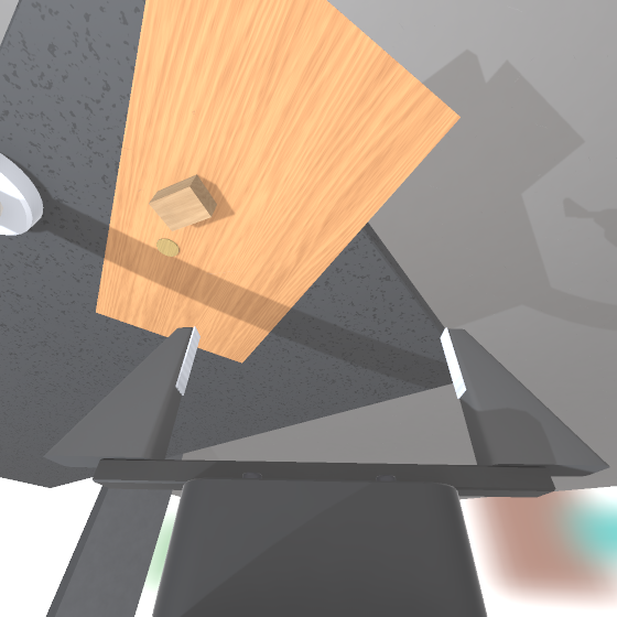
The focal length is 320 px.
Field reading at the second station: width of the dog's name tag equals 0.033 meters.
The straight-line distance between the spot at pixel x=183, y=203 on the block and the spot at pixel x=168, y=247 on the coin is 0.08 meters.
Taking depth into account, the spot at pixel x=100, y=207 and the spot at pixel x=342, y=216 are 0.236 meters apart.
